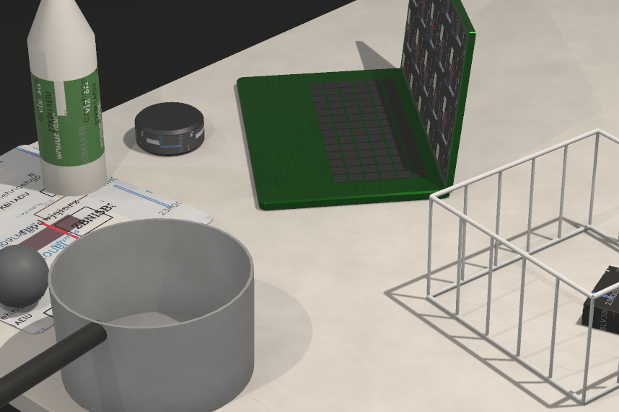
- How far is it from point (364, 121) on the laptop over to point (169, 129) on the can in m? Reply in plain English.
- About 0.25 m apart.
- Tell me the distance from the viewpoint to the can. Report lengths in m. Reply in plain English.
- 2.11 m, roughly.
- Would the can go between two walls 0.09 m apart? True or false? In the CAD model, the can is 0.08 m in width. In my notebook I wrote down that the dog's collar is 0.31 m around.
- True.
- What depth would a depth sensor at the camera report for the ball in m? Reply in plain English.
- 1.73 m from the camera.
